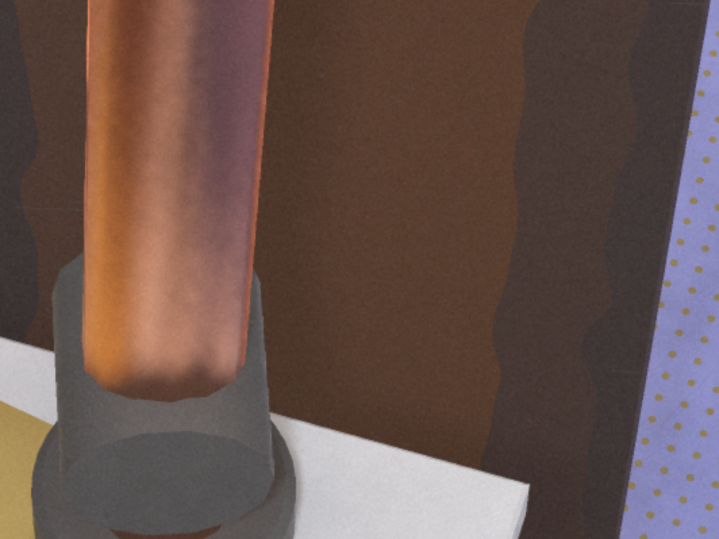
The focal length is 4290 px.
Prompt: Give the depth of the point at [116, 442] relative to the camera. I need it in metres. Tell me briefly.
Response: About 1.55 metres.

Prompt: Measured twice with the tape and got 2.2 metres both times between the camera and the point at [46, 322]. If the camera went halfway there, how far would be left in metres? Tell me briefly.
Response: Going by the figure you gave, it's 1.1 metres.

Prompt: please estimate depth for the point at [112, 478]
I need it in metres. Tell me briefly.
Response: That's 1.58 metres.

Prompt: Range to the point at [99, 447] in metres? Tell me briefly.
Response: It's 1.56 metres away.

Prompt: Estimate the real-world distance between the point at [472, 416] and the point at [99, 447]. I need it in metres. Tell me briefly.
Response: Straight line: 0.61 metres.

